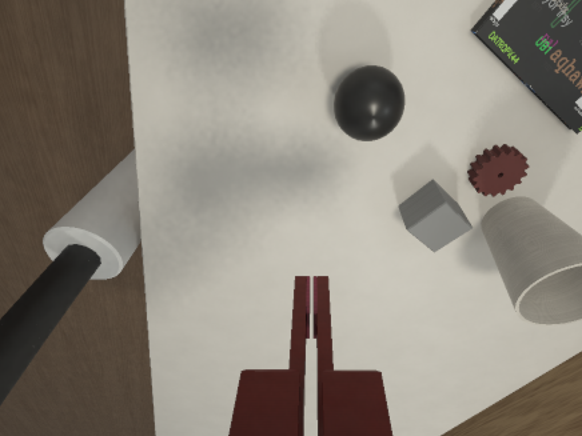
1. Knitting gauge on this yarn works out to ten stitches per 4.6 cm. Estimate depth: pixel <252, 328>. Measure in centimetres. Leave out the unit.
50.6
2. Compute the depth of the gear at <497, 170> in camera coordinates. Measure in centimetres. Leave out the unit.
28.8
